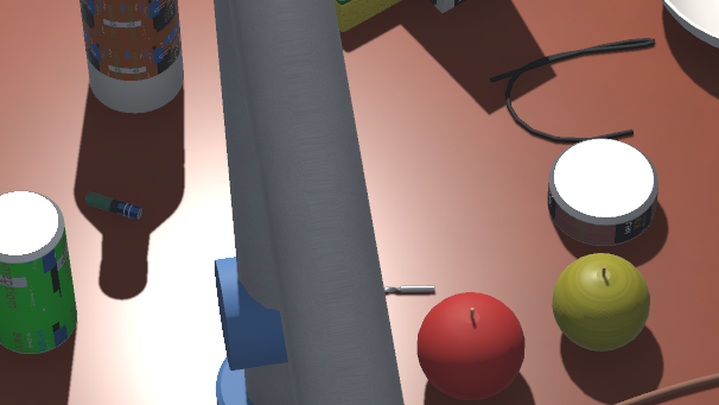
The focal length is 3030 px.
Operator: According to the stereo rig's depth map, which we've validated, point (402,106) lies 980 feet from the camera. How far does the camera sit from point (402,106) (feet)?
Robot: 980 feet can't be right. It looks like about 8 feet.
